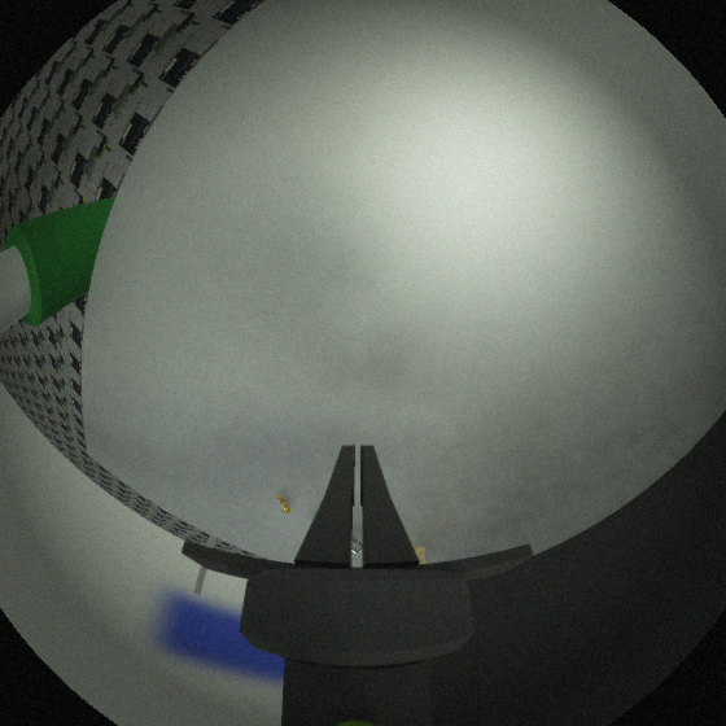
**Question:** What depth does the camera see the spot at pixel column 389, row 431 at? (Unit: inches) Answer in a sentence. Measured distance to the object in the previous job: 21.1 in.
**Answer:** Relative to the camera, the spot at pixel column 389, row 431 sits at a depth of 6.6 in.

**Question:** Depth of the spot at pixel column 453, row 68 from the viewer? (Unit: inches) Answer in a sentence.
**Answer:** The camera is separated from the spot at pixel column 453, row 68 by 2.3 in.

